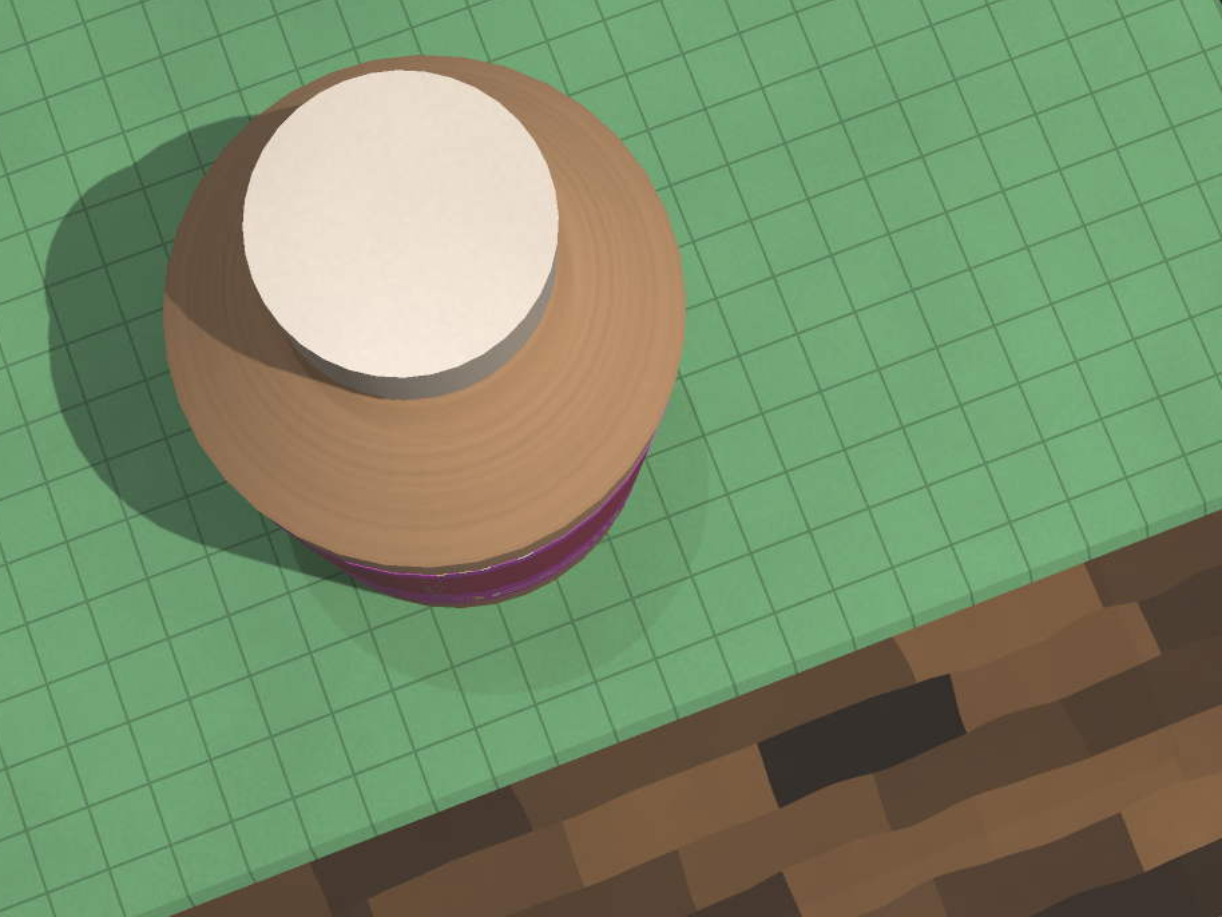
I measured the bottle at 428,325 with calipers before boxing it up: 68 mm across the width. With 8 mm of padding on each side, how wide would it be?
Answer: That comes to 84 mm.
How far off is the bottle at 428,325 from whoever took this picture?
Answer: 210 mm.
